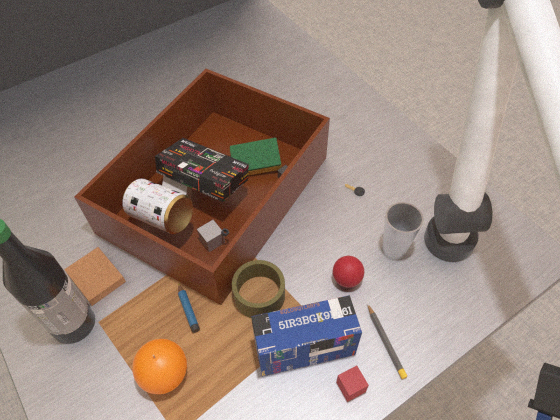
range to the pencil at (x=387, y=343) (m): 0.86
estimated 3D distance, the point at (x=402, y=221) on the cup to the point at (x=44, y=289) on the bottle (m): 0.6
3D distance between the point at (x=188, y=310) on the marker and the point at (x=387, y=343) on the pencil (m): 0.34
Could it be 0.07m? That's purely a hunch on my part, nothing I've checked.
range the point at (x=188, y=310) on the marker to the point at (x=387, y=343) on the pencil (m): 0.34
